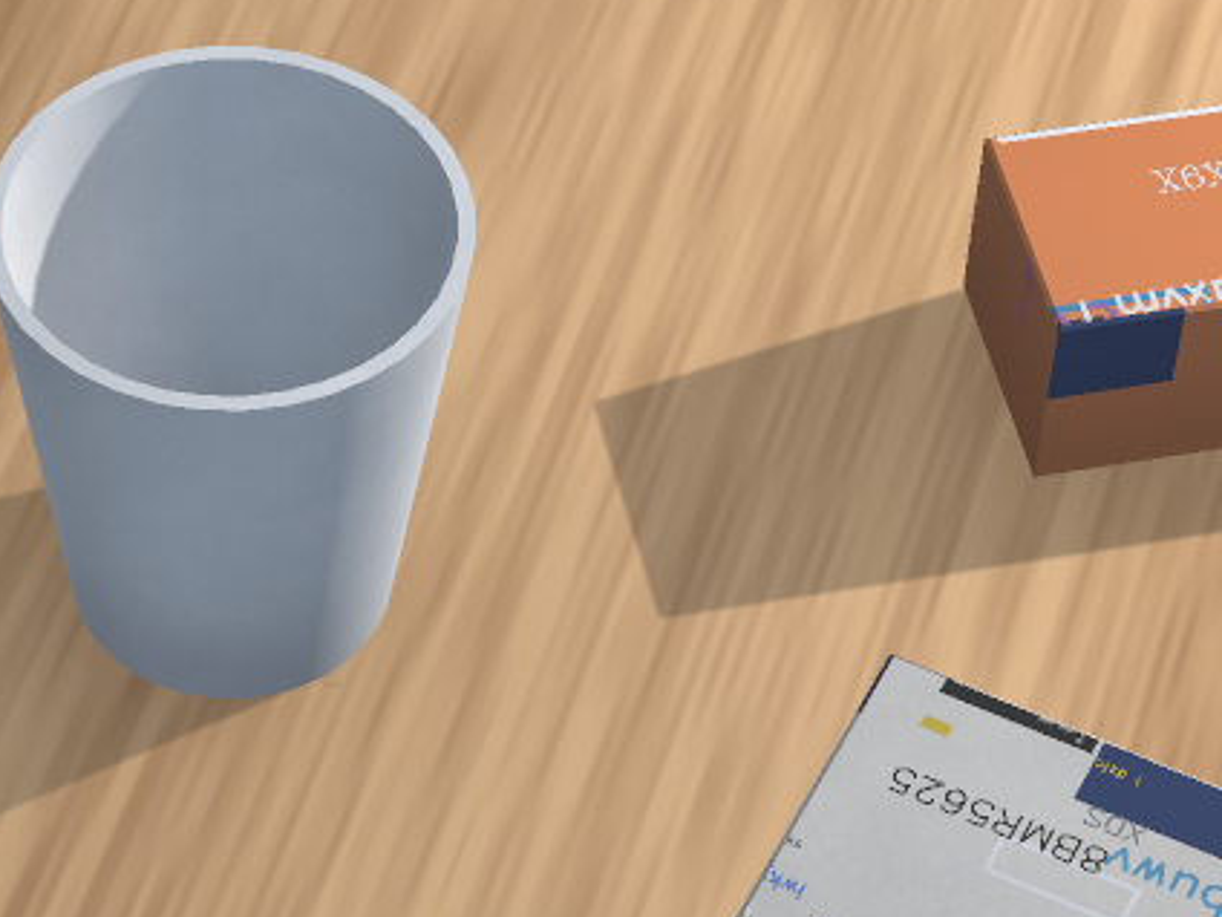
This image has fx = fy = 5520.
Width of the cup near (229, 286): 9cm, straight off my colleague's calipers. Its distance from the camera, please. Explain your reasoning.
Real size = 9.0 cm (your figure)
Edge pixels: (2, 314), (431, 419)
Size in pixels = sqrt((431 - 2)^2 + (419 - 314)^2) = 442 px
Depth = focal length * real size / size in pixels = 5520 * 9.0 / 442 = 112.4 cm
